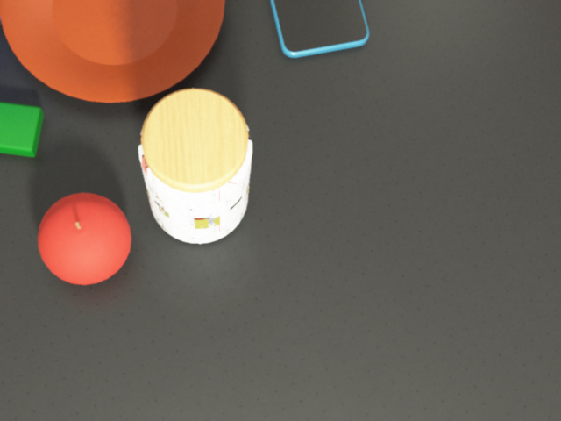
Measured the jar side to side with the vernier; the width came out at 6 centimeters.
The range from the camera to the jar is 54 centimeters.
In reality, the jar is 6 centimeters wide.
